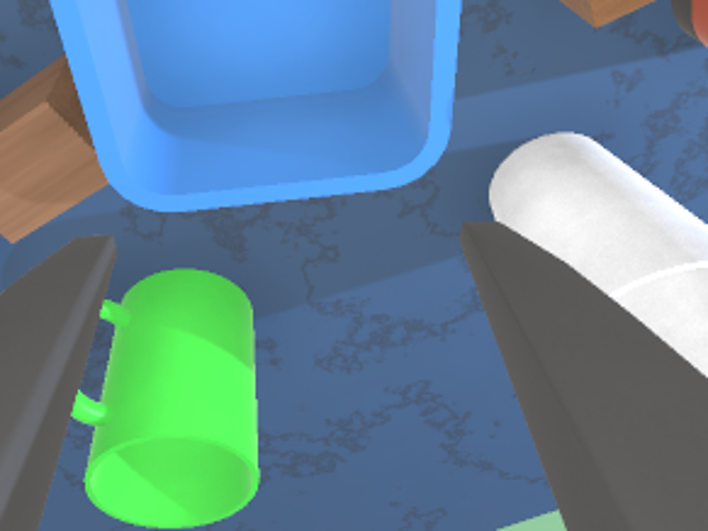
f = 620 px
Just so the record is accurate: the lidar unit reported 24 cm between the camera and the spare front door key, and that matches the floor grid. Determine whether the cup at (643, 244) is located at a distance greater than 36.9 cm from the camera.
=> no
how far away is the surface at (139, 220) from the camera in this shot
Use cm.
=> 31.5 cm
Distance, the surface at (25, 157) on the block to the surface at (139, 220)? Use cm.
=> 9.4 cm
